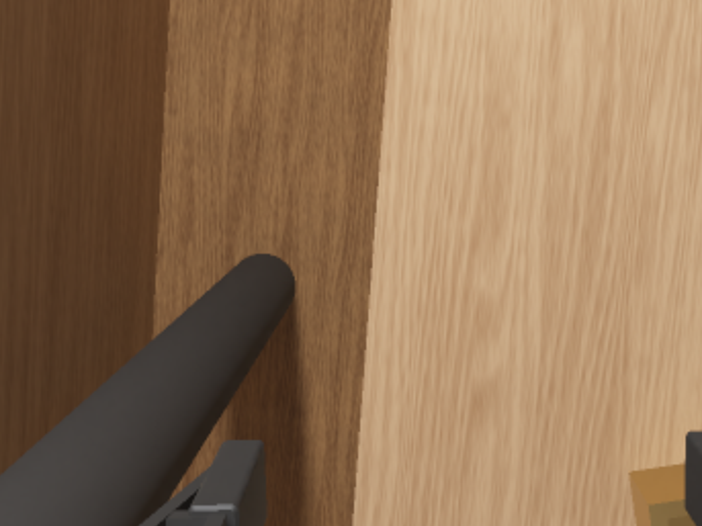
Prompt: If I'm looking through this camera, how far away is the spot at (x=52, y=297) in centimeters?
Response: Approximately 91.3 centimetres.

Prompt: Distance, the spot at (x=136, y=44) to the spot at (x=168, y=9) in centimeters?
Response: I get 14.7 centimetres.

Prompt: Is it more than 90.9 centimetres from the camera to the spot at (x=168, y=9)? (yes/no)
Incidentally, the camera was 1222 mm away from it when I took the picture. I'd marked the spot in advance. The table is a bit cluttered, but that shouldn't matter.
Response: Yes.

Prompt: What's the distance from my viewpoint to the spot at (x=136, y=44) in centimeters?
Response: That's 109.7 centimetres.

